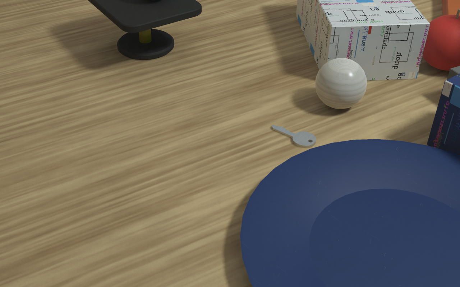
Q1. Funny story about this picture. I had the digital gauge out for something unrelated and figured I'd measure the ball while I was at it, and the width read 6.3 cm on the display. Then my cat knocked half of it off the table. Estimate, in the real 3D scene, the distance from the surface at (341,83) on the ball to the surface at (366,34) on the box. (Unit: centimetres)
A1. about 9.9 cm

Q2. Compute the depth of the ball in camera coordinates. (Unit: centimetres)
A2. about 68.9 cm

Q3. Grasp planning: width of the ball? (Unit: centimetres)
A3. 6.3 cm

